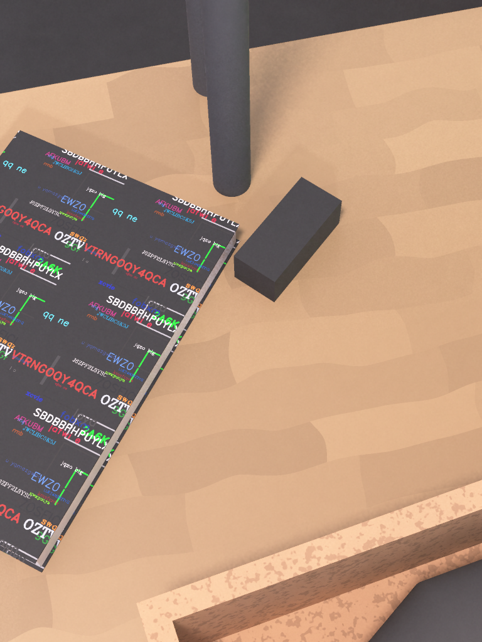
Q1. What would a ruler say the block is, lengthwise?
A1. 66 mm

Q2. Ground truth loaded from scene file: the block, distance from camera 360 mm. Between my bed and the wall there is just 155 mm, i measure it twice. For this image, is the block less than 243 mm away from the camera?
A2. no

